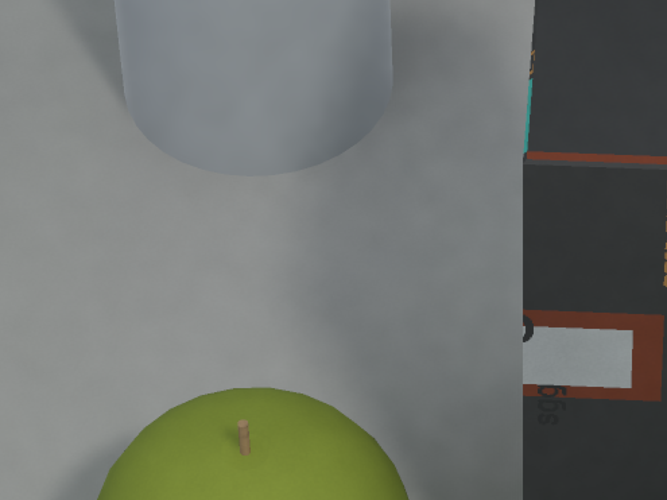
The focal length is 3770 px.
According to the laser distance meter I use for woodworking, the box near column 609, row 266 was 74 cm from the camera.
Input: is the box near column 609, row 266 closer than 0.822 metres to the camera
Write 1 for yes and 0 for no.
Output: 1
